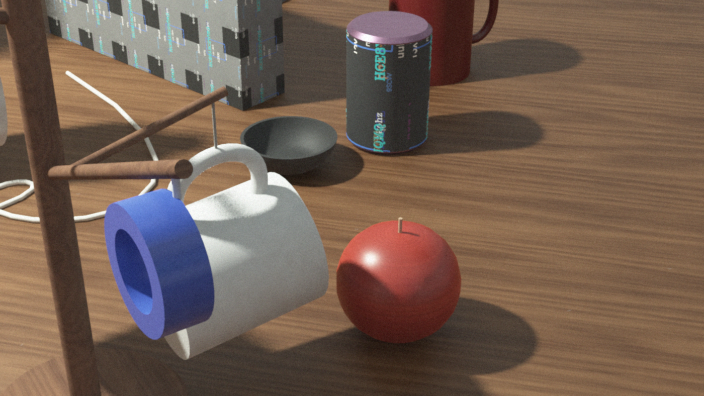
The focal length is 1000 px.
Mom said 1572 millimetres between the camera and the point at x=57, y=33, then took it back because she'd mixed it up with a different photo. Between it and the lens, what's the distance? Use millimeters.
1138

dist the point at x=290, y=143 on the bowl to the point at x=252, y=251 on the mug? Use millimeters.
344

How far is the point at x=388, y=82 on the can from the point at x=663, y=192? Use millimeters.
247

